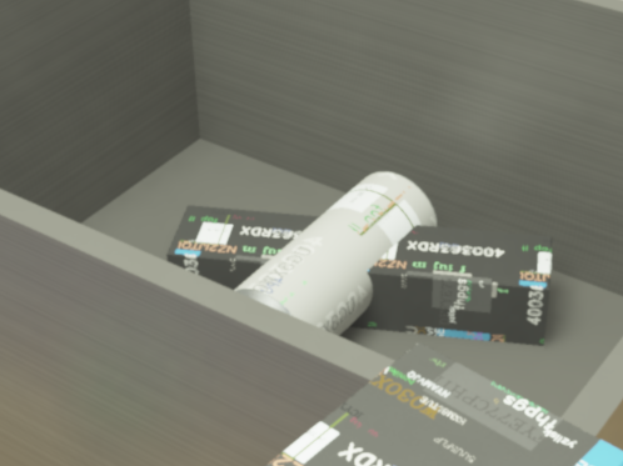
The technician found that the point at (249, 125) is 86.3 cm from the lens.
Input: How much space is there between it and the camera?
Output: 86.3 cm
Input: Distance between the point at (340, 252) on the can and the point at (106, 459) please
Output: around 18.5 cm
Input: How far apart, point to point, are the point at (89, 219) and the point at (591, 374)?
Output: around 31.8 cm
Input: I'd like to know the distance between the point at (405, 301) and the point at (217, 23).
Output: around 23 cm
